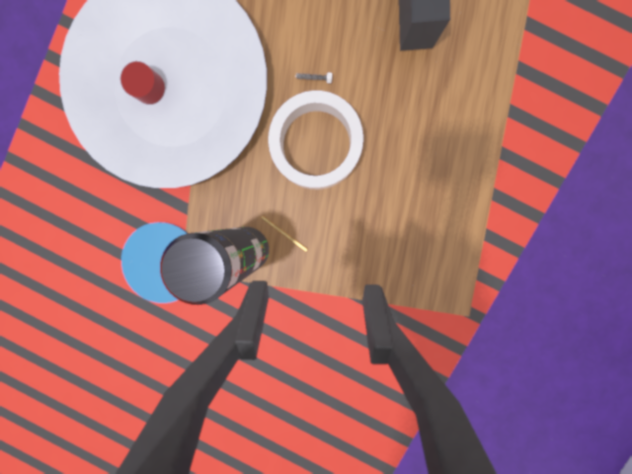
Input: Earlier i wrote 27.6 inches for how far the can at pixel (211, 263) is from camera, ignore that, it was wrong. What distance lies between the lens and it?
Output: Depth: 7.8 inches.
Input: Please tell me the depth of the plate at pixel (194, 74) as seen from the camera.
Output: The plate at pixel (194, 74) sits about 12.5 inches away.
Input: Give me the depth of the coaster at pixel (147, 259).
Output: 13.2 inches, roughly.
